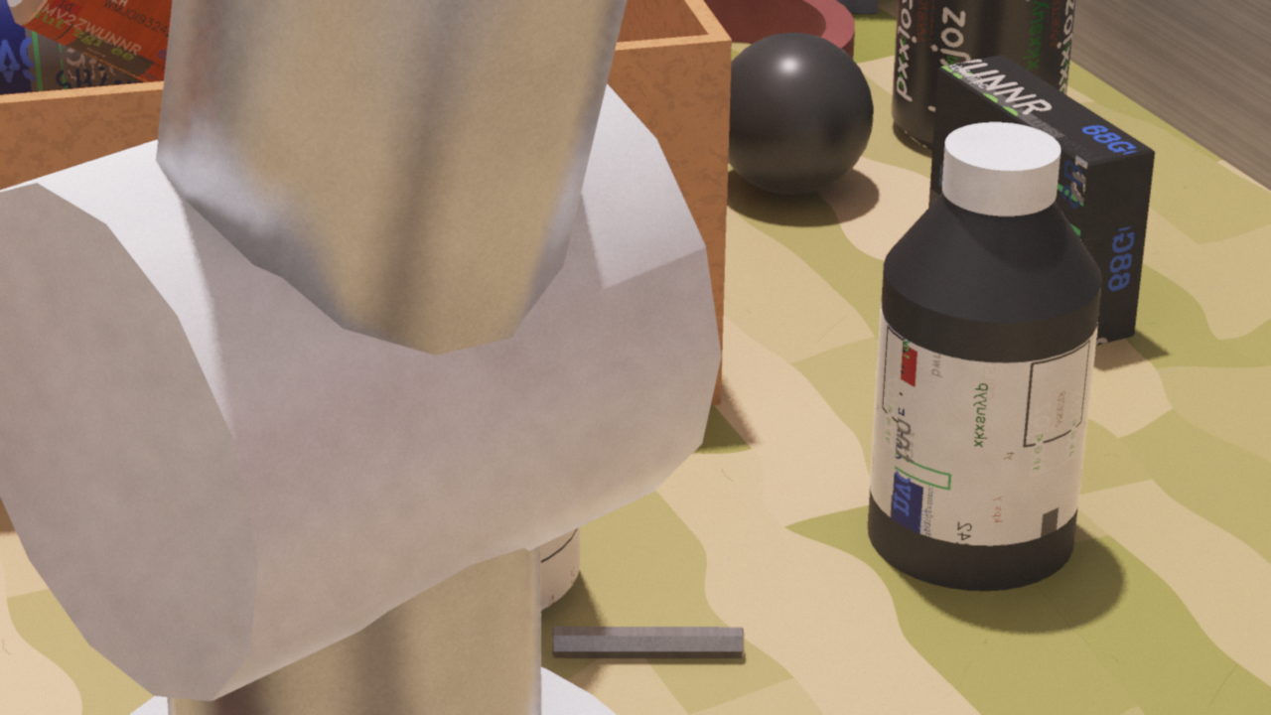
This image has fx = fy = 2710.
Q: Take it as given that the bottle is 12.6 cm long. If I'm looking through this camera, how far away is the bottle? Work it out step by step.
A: Physical size ≈ 12.6 cm, as given
Edge pixels: (970, 590), (1003, 123)
Size in pixels = sqrt((1003 - 970)^2 + (590 - 123)^2) = 468 px
Depth = focal length * physical size / size in pixels = 2710 * 12.6 / 468 = 73.0 cm
